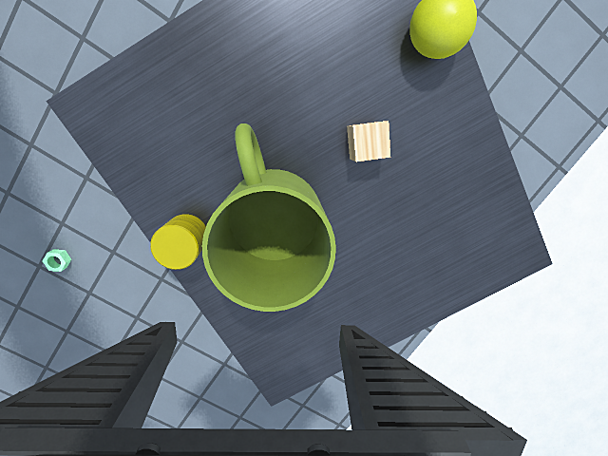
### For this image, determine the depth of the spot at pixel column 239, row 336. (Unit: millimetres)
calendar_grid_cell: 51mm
320mm.

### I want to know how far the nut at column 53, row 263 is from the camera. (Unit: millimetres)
290mm.

